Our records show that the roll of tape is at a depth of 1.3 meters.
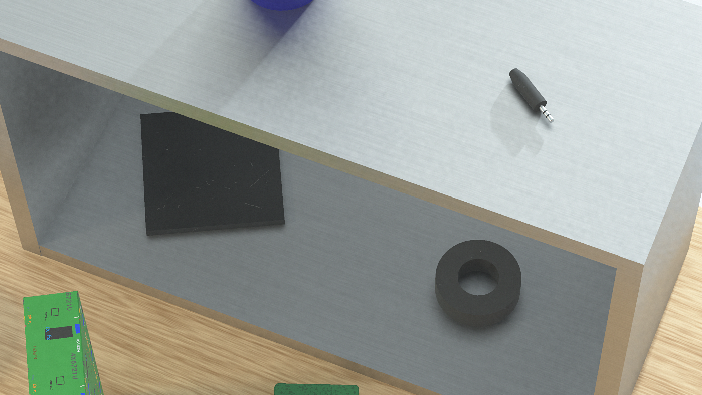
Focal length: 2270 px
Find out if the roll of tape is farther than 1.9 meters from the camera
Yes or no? No.
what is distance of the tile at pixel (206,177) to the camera 1.4 meters from the camera.
